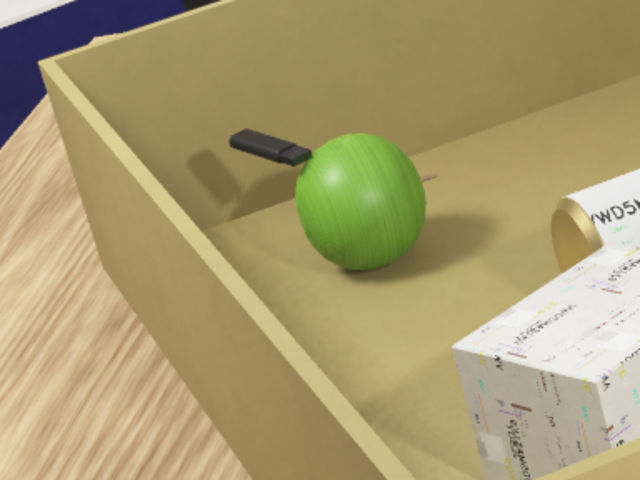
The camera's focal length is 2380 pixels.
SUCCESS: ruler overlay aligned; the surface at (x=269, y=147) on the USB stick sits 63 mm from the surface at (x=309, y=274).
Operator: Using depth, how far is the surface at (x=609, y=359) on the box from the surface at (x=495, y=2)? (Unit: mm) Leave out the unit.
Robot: 407
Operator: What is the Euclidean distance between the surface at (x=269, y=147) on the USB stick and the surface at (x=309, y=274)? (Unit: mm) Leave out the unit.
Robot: 63
